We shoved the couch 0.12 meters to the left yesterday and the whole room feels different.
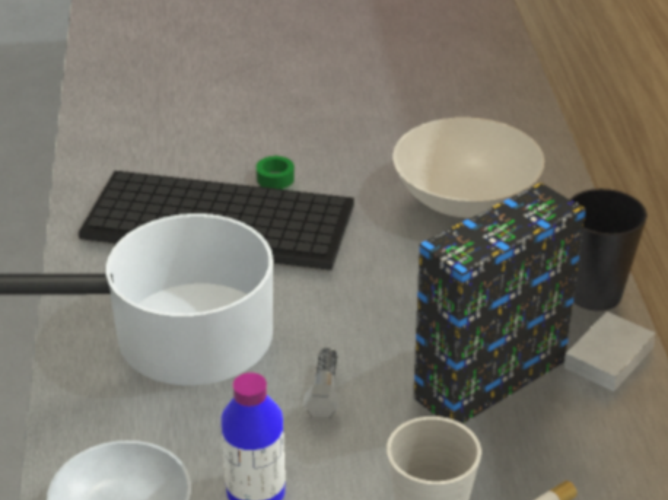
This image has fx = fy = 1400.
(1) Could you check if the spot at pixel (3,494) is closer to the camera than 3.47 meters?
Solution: Yep
